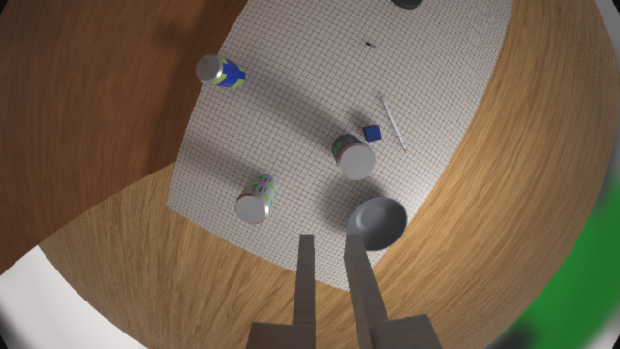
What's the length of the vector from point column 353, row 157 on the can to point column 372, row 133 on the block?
I'd say 0.113 m.
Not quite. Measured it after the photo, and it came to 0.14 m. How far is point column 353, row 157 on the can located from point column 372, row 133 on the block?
It comes to 0.14 m.
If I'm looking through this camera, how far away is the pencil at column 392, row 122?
The camera is 0.548 m from the pencil at column 392, row 122.
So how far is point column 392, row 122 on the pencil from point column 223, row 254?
Straight line: 1.658 m.
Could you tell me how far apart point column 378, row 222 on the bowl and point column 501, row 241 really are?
Straight line: 2.174 m.
